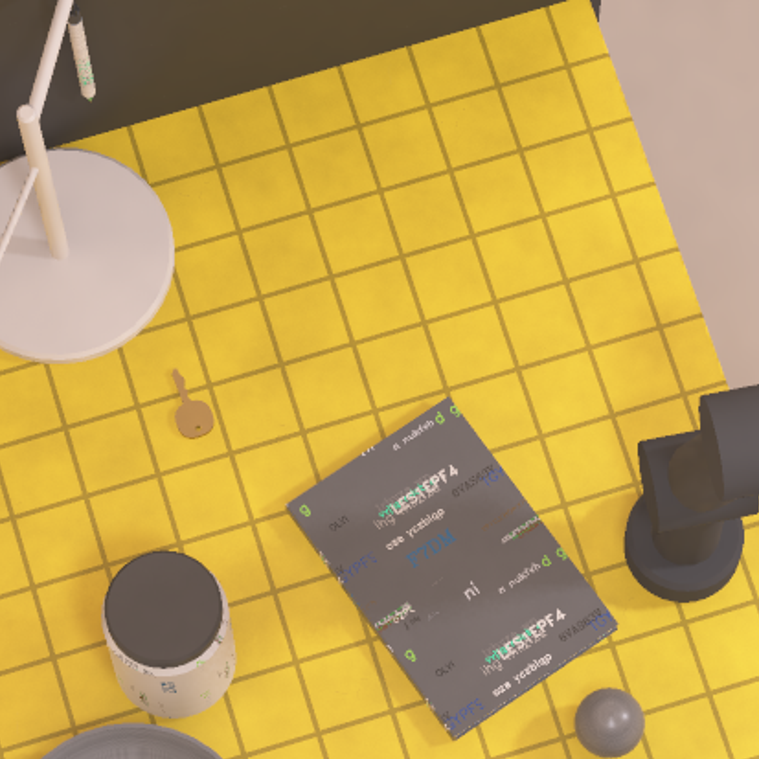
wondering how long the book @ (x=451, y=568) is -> 0.6 feet
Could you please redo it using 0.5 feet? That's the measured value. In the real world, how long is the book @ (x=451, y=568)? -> 0.5 feet
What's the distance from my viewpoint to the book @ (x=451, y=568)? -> 6.4 feet
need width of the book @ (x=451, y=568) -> 0.3 feet
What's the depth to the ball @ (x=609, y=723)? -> 6.2 feet
